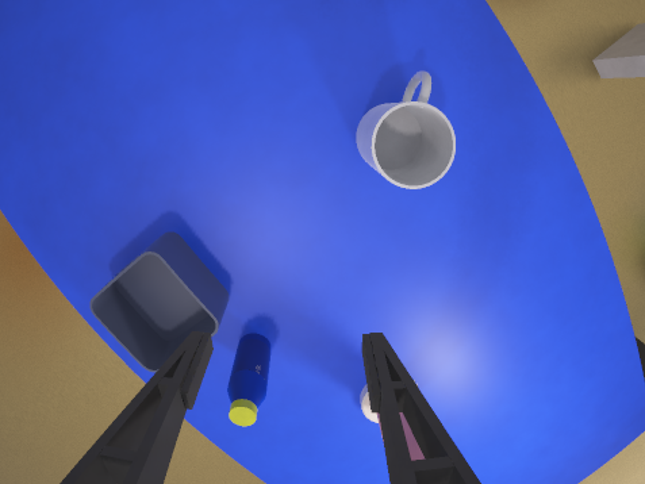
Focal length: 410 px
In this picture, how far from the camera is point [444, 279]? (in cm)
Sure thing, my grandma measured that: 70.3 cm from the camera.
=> 70.3 centimeters.
